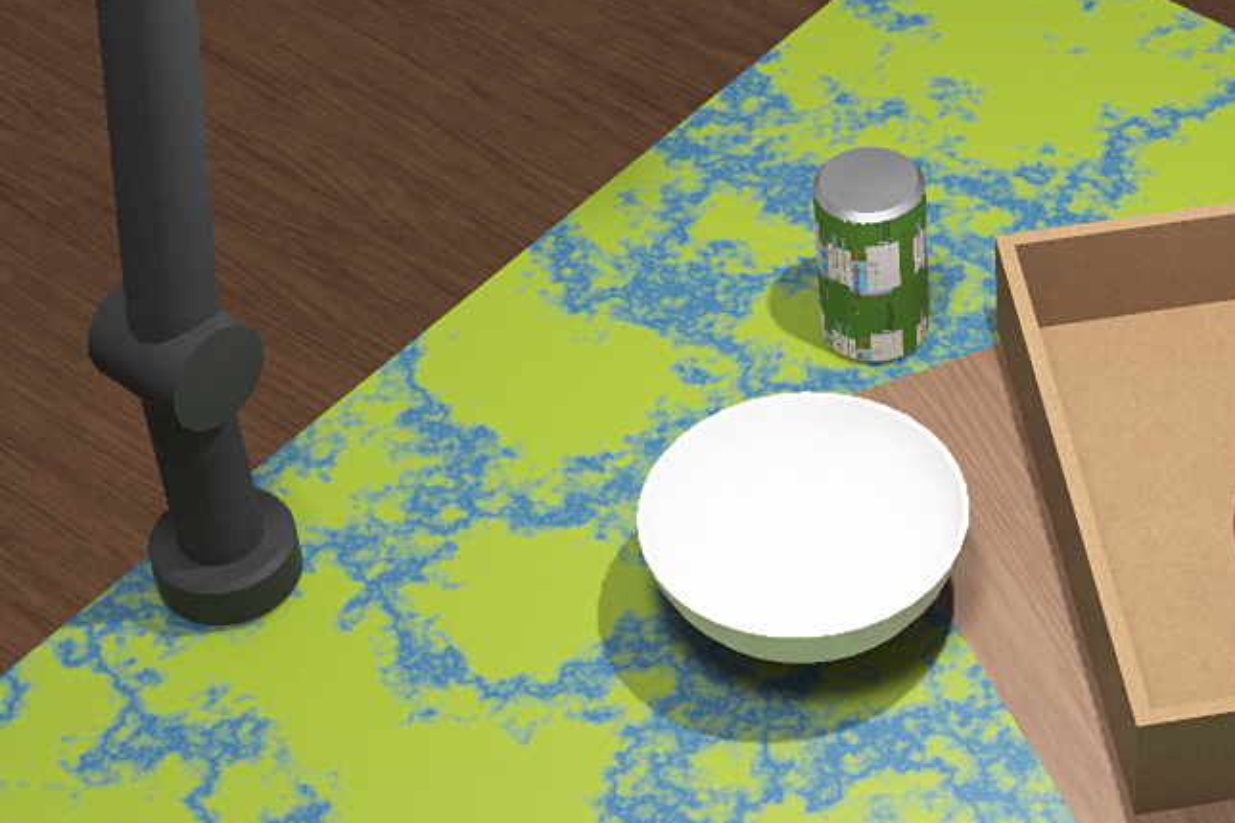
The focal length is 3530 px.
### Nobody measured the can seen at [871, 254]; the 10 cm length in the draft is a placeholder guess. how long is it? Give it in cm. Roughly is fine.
13 cm end to end.

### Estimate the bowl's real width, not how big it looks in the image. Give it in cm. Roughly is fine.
18 cm wide.

